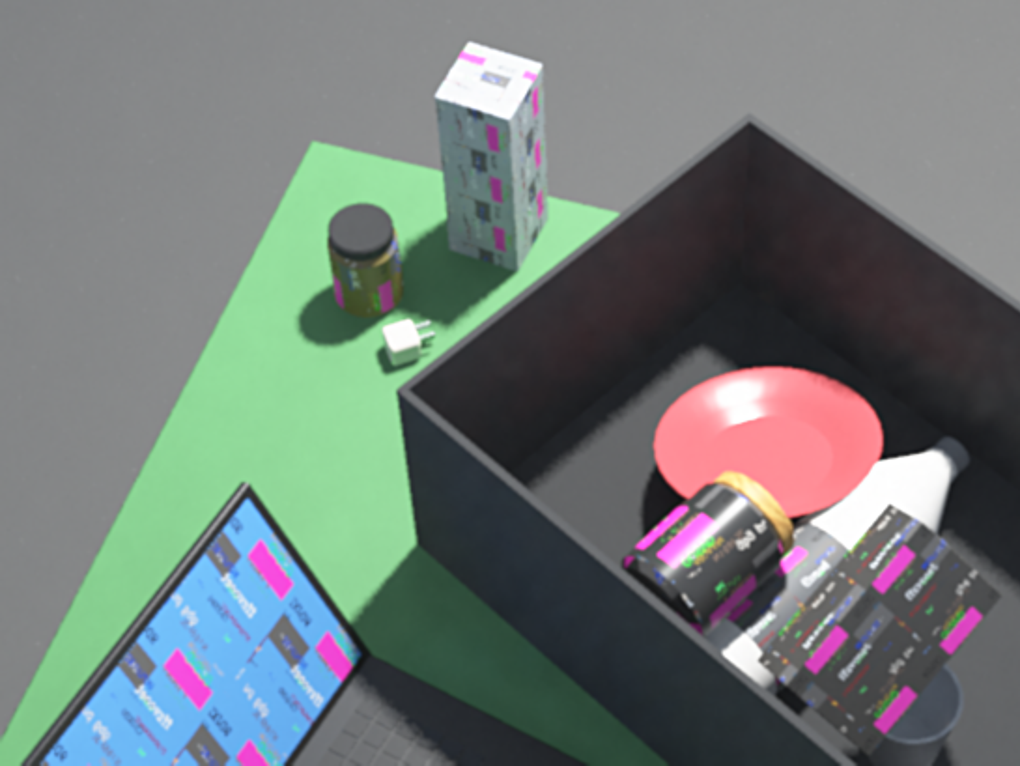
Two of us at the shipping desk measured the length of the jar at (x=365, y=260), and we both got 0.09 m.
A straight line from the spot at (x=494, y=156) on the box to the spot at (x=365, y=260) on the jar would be 0.13 m long.
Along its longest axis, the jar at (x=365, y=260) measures 0.09 m.
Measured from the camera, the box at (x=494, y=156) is 1.83 m away.
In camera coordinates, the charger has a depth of 1.86 m.
